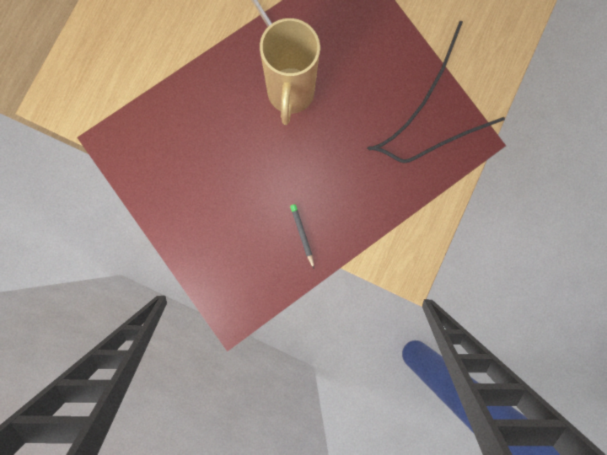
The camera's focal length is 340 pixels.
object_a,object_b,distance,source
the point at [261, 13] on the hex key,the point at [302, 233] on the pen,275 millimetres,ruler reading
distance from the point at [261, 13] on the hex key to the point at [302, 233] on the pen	275 millimetres
